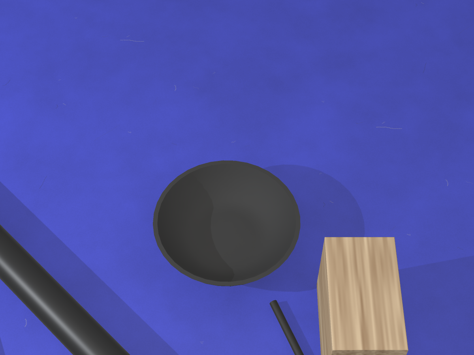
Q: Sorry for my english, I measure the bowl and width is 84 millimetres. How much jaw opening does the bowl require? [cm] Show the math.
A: Real span ~ 8.4 cm (as stated)
No estimate is needed, so the answer is 8.4 cm.
